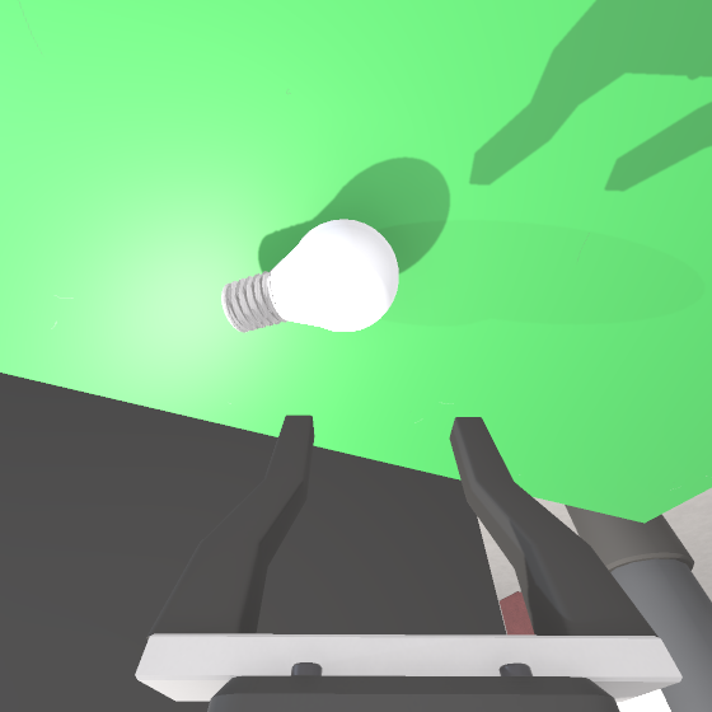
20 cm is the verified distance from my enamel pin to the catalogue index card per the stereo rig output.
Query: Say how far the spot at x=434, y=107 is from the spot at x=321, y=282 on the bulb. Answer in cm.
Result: 8.4
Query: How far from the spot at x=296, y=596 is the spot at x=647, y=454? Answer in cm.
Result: 40.8
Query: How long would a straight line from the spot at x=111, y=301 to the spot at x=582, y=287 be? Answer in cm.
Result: 26.5
